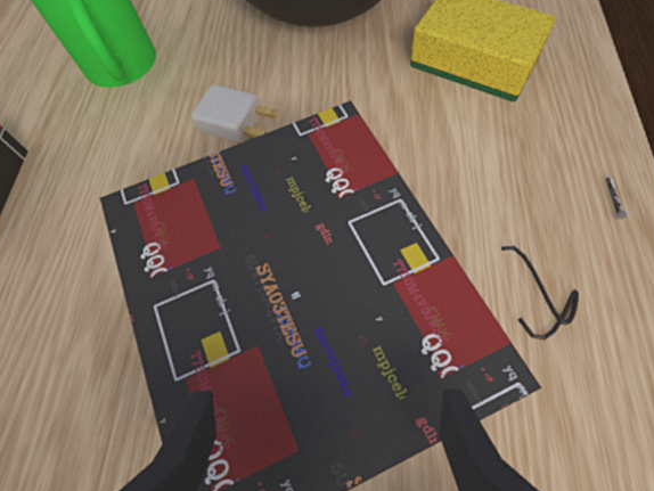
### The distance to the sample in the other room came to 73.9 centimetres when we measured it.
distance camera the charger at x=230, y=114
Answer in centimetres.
32.8

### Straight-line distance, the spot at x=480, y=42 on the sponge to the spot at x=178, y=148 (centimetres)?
24.4

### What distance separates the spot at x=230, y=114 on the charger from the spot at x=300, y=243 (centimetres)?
16.7

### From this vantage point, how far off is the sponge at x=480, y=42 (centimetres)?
31.9

